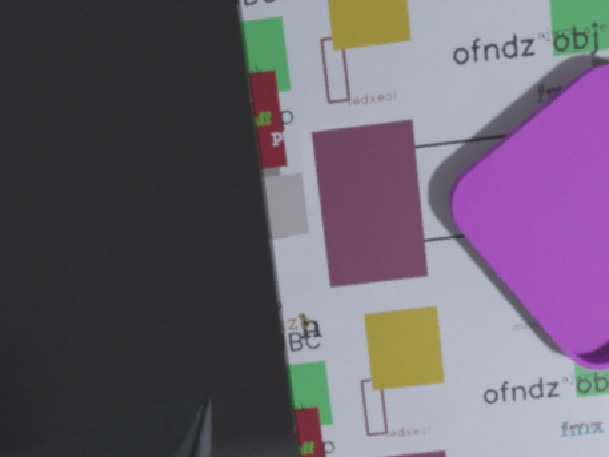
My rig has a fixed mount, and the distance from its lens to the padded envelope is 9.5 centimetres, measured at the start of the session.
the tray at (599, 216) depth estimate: 41.3 centimetres
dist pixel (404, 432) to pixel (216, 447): 85.8 centimetres
